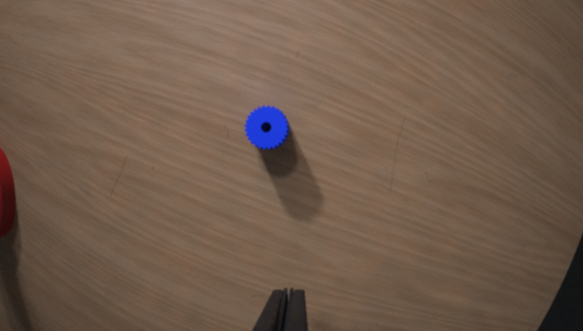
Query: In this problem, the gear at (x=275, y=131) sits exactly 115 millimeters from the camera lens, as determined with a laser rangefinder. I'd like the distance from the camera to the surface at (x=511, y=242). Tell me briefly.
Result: 131 millimeters.
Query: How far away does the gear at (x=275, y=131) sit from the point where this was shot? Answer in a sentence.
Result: No need to estimate: it's 115 millimeters.
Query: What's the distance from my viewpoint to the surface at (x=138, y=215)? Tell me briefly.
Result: 137 millimeters.
